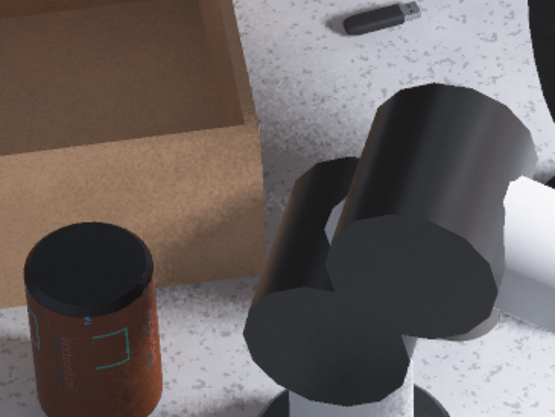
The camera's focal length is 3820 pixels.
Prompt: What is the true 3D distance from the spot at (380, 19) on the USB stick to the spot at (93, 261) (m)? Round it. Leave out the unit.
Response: 0.4

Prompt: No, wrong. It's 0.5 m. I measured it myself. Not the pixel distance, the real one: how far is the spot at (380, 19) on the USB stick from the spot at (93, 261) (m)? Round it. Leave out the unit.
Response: 0.5

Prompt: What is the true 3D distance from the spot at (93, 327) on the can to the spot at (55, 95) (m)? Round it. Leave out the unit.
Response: 0.4

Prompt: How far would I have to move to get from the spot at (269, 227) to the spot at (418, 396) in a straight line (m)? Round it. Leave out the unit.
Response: 0.3

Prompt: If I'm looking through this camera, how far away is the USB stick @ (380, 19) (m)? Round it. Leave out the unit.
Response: 3.4

